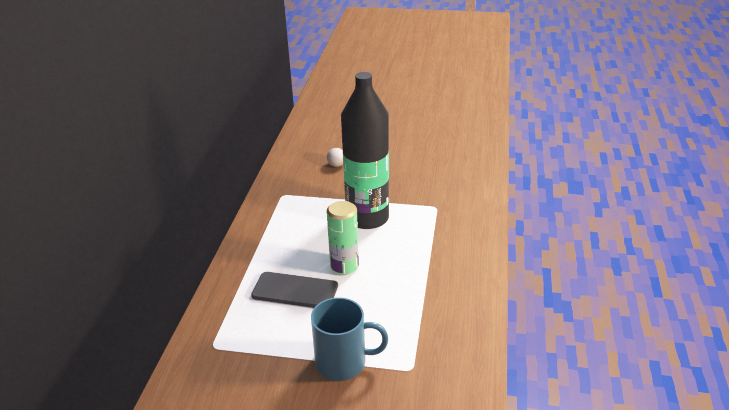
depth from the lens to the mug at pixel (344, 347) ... 105 cm
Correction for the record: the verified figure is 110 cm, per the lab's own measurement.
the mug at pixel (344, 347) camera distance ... 110 cm
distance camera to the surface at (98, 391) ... 146 cm
